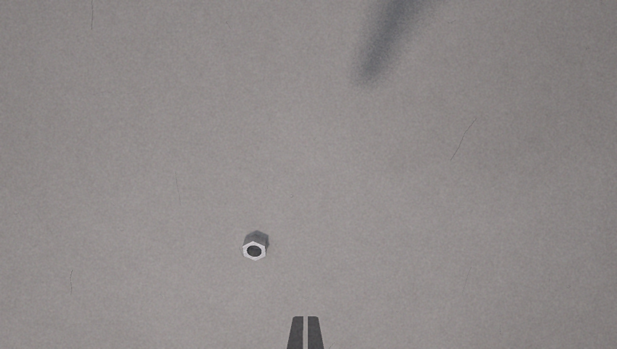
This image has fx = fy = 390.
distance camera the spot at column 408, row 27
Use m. around 0.208 metres
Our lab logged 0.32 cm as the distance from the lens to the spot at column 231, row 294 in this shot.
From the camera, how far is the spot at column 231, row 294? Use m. About 0.315 metres, going by the photo. Is 0.32 cm a typo?
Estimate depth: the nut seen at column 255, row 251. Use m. around 0.287 metres
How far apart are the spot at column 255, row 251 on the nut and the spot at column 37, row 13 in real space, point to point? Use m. around 0.196 metres
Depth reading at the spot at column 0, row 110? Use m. around 0.242 metres
